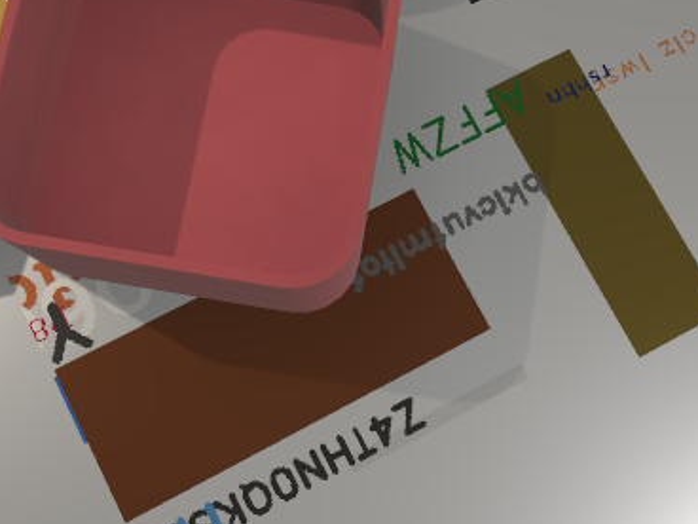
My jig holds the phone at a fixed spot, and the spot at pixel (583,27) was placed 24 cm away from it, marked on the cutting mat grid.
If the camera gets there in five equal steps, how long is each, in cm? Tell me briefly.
It works out to 4.8 cm.
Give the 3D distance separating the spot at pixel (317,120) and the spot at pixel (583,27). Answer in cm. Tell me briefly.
7.5 cm
